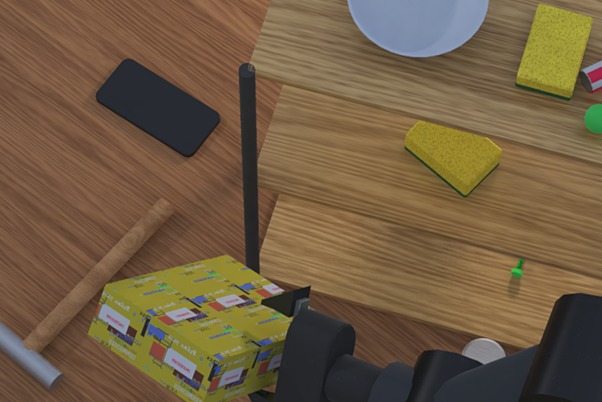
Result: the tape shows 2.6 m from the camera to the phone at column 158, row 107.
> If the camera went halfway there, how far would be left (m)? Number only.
1.3
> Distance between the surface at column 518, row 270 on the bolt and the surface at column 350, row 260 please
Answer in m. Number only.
0.21
